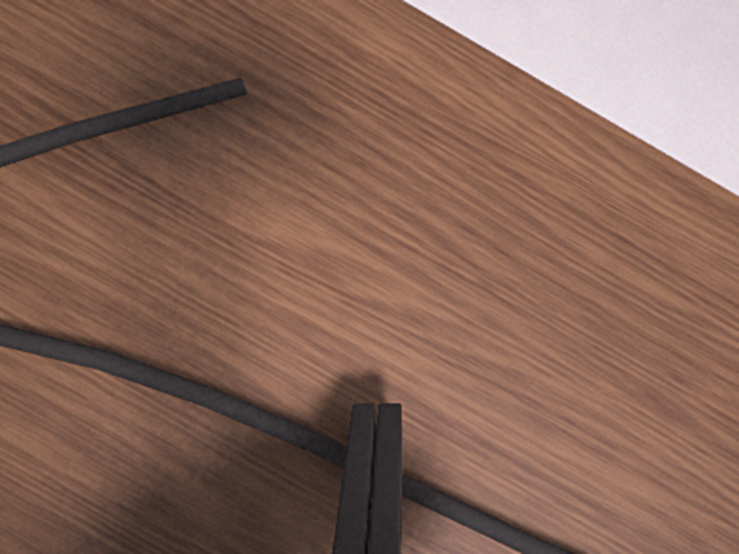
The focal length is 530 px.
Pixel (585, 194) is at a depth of 21.4 cm.
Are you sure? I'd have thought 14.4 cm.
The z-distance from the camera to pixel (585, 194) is 21.4 cm.
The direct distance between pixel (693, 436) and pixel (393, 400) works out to 11.5 cm.
